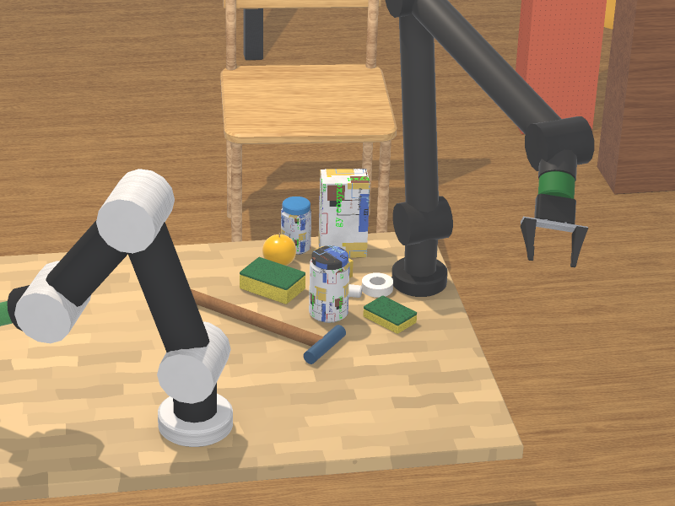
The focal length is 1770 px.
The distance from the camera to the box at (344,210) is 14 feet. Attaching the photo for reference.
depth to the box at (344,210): 14 feet.
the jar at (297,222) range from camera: 14.1 feet.
